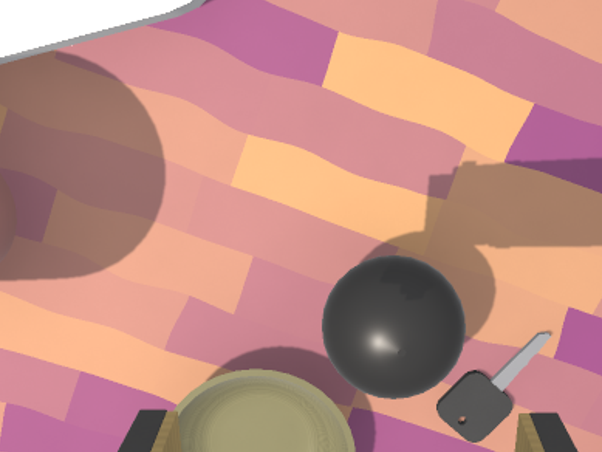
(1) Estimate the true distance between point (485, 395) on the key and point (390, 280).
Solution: 9 cm
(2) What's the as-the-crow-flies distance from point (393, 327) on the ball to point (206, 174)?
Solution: 10.3 cm
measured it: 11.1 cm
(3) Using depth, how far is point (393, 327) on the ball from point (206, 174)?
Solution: 11.1 cm
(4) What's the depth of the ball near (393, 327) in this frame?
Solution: 28.3 cm
